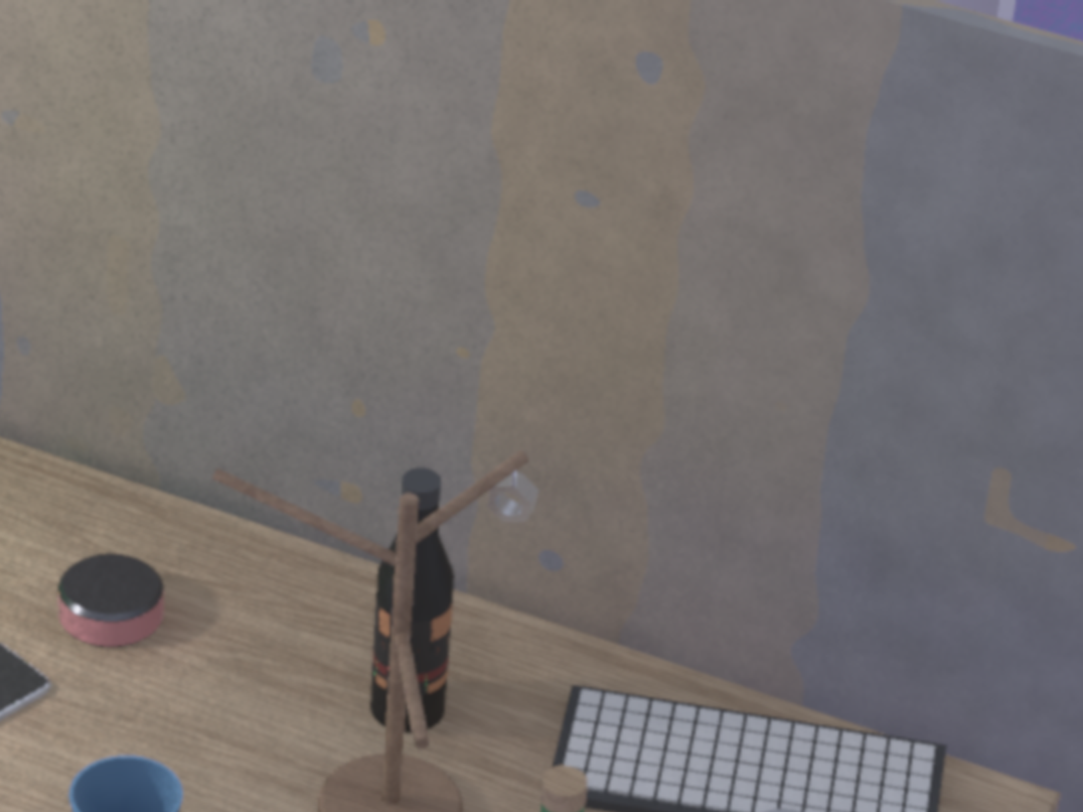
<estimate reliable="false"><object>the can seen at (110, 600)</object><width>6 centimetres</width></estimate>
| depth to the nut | 283 centimetres |
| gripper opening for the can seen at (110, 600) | 8 centimetres |
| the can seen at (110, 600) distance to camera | 305 centimetres |
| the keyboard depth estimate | 297 centimetres |
